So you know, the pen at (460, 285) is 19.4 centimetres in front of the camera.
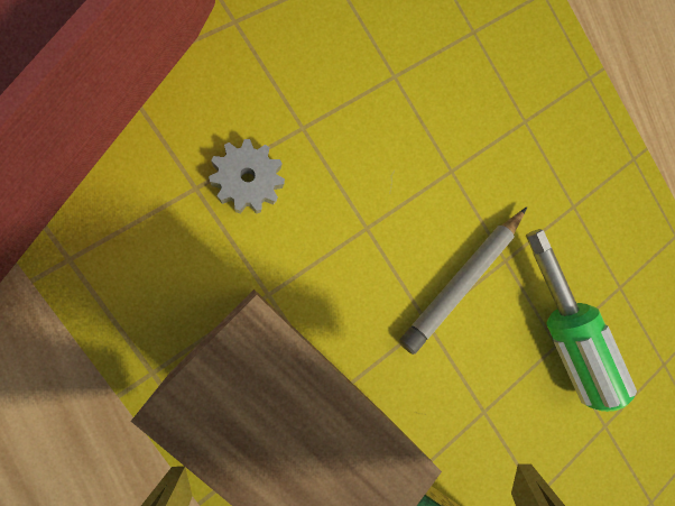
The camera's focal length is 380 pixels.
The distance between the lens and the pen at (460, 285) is 19.4 centimetres.
